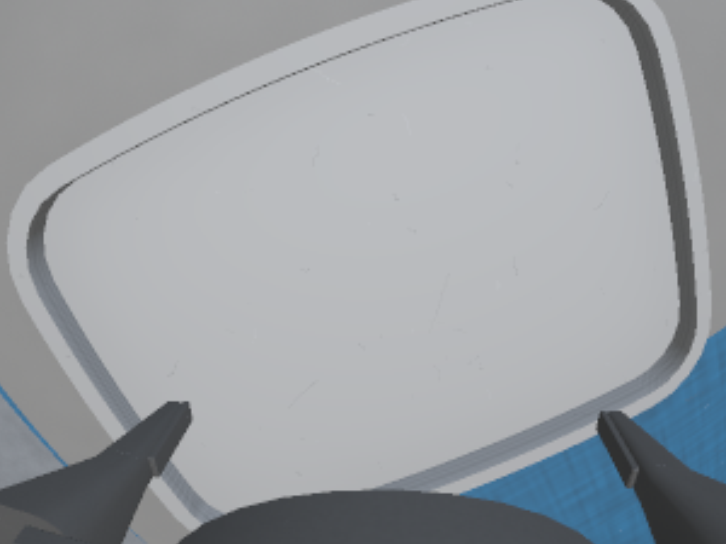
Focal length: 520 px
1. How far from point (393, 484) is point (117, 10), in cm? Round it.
Approximately 19 centimetres.
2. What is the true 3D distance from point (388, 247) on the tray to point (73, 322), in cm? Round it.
Approximately 11 centimetres.
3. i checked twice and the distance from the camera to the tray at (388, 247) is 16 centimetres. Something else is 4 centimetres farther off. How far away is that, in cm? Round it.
20 centimetres.
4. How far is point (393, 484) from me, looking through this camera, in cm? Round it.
Approximately 19 centimetres.
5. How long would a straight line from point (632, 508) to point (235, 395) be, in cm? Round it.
Approximately 21 centimetres.
